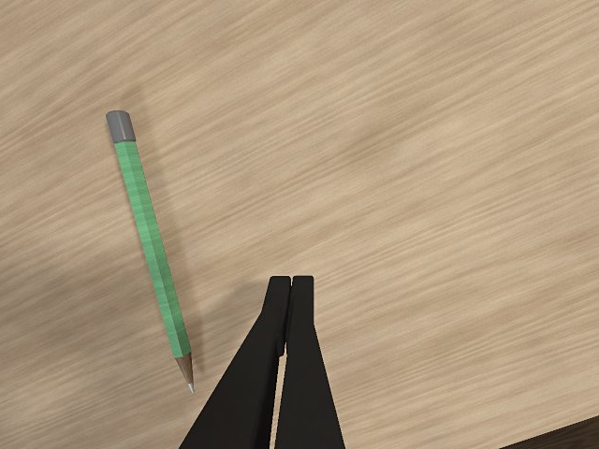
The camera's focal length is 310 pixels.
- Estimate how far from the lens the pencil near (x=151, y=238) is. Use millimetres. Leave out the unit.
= 148
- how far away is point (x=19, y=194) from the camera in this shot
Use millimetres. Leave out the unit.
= 163
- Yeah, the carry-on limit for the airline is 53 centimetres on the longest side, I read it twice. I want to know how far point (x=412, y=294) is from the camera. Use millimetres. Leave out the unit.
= 146
